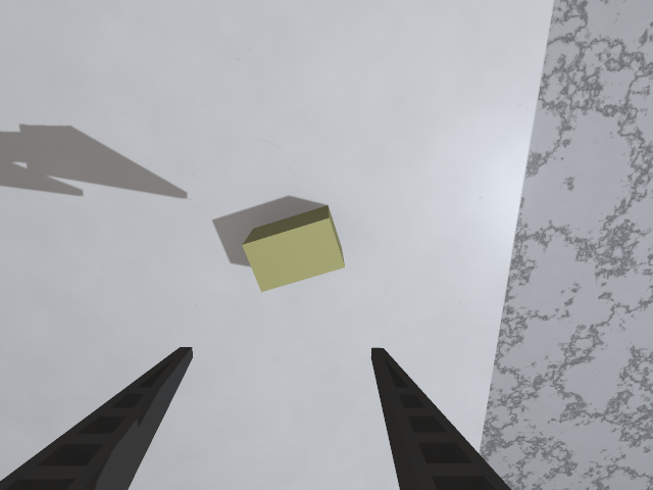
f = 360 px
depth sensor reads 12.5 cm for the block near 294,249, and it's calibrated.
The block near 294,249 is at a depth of 12.5 cm.
